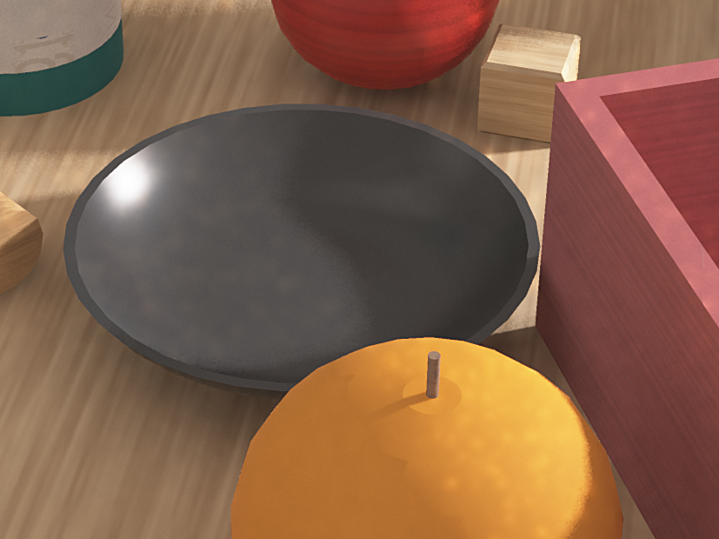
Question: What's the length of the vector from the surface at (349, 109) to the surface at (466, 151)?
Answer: 37 mm

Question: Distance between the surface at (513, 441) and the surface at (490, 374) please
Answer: 19 mm

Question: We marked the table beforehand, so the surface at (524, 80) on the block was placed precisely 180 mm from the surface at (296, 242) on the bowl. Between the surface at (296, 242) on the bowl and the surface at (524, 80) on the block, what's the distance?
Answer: 180 mm

